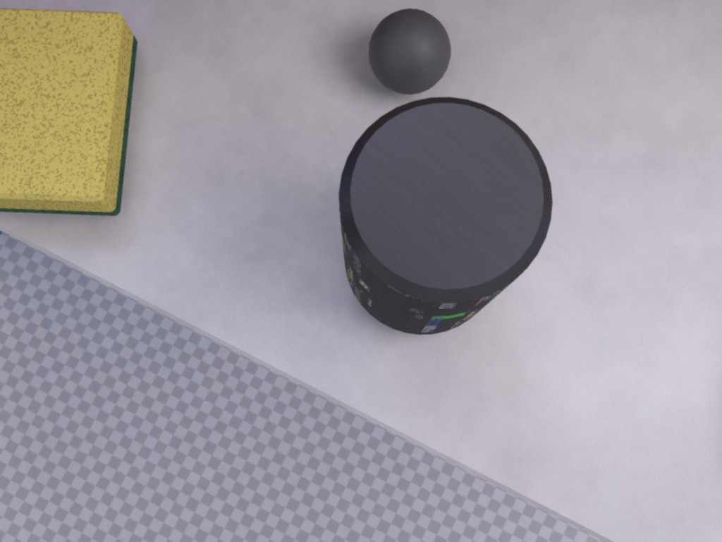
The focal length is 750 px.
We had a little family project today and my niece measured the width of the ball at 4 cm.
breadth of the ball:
4 cm
